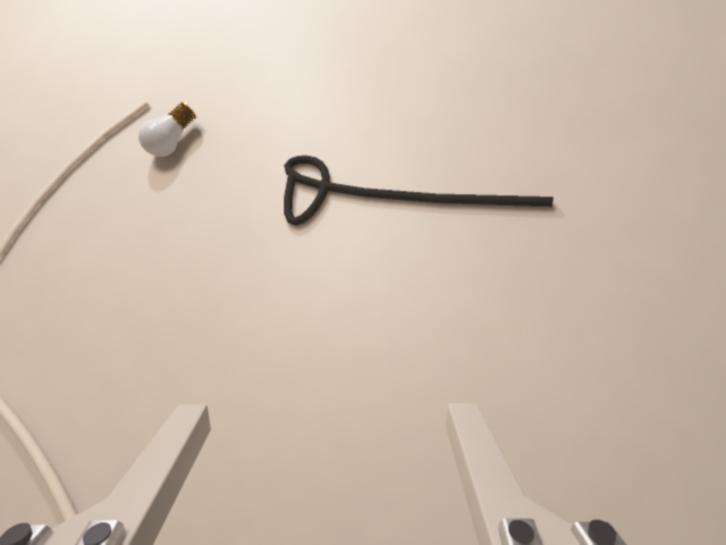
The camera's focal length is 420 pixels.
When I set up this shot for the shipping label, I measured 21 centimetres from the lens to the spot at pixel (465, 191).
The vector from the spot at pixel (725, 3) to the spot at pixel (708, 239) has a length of 15 centimetres.
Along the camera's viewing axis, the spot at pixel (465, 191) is 21 centimetres out.
